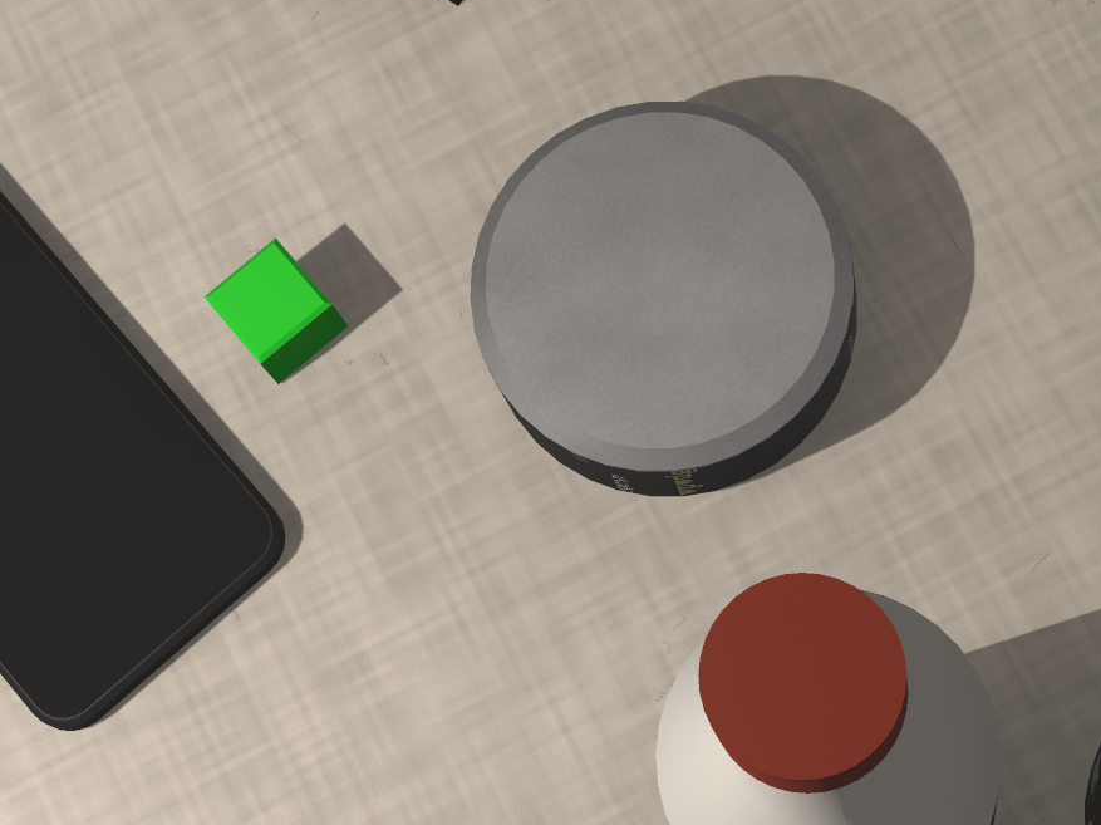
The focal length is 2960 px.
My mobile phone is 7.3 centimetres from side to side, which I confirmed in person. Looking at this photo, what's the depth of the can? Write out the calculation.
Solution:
Physical size ≈ 8.4 cm
Edge pixels: (474, 331), (852, 268)
Size in pixels = sqrt((852 - 474)^2 + (331 - 268)^2) = 383 px
Depth = focal length * physical size / size in pixels = 2960 * 8.4 / 383 = 64.9 cm
